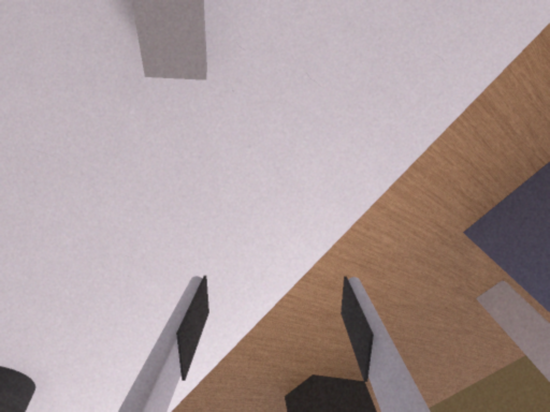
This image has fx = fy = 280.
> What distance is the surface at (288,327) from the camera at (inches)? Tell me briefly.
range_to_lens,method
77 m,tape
It looks closer to 77.1 inches, so I'd double-check that 77 m.
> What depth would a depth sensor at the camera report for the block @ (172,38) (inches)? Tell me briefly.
Depth: 4.1 inches.
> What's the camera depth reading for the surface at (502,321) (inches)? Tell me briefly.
I'd estimate 79.2 inches.
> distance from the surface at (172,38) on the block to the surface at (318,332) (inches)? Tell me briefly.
88 inches
